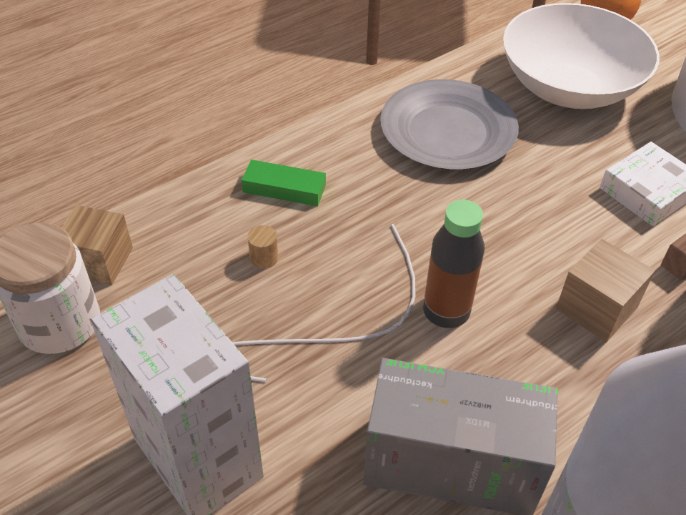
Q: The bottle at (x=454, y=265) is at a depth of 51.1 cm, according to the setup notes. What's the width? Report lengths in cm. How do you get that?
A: Distance from the camera = 51.1 cm (from the question)
Edge pixels: (430, 260), (480, 267)
Size in the image = sqrt((480 - 430)^2 + (267 - 260)^2) = 50 px
Focal length: about 820 px
Actual size = distance from the camera * size in the image / focal length = 51.1 * 50 / 820 = 3.1 cm
